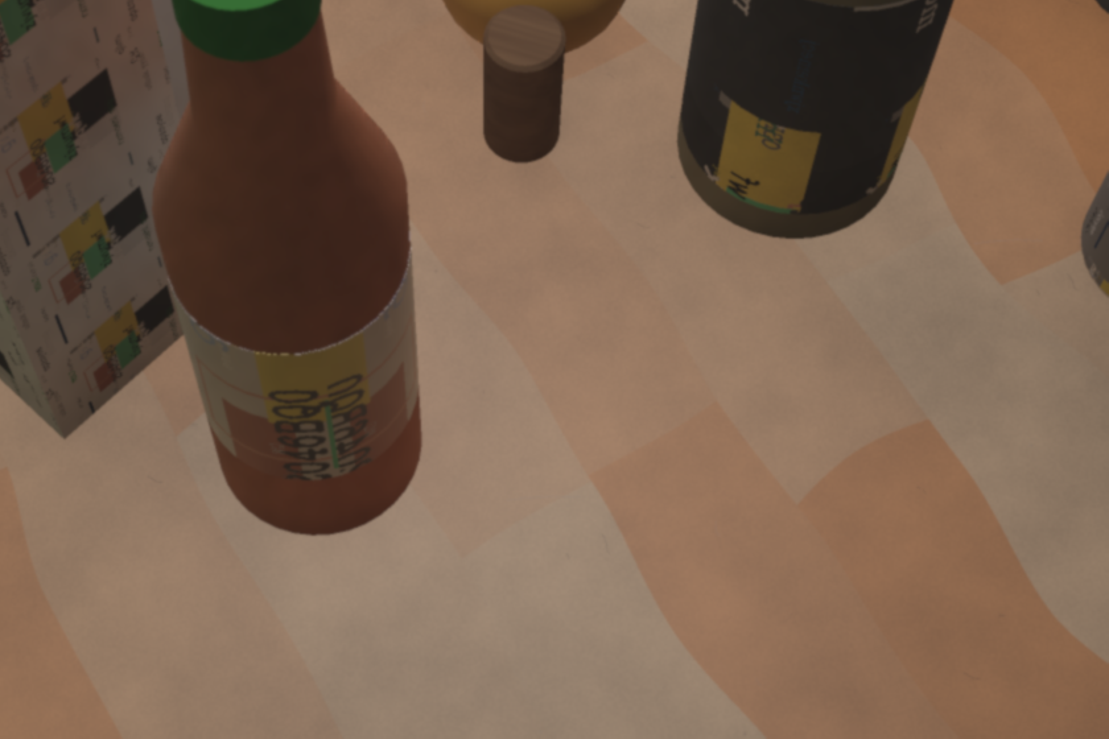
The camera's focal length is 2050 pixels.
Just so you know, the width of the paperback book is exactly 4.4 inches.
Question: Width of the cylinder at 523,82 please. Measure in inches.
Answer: Just about 0.9 inches.

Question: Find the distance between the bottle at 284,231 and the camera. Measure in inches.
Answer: Looks like 17.8 inches.

